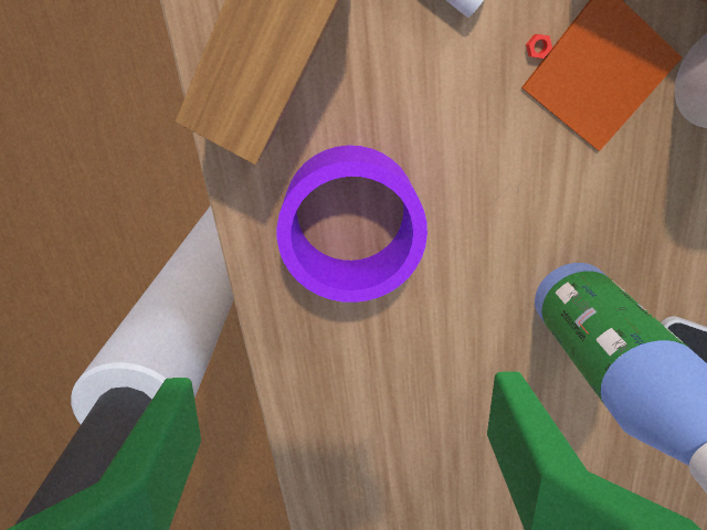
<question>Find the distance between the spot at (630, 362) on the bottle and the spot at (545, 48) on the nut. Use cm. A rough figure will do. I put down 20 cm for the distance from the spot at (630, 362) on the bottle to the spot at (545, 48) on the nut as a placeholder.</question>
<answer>About 19 cm, straight-line.</answer>
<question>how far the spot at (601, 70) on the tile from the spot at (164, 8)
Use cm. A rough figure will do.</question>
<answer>I get 27 cm.</answer>
